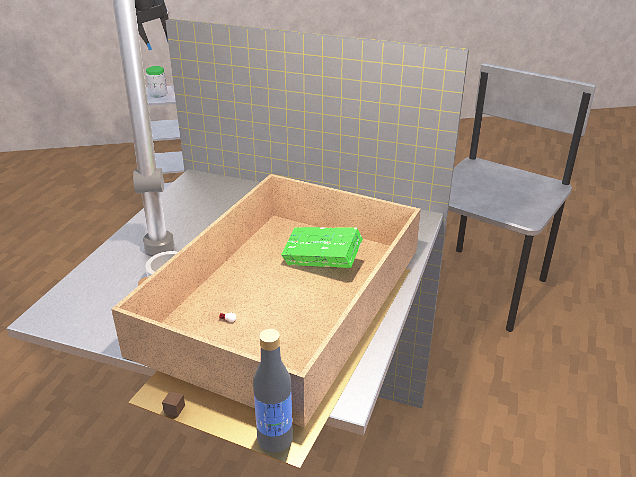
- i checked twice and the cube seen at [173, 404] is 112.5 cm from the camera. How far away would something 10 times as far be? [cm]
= 1125
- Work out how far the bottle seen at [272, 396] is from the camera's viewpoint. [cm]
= 100
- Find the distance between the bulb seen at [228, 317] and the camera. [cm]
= 133.3
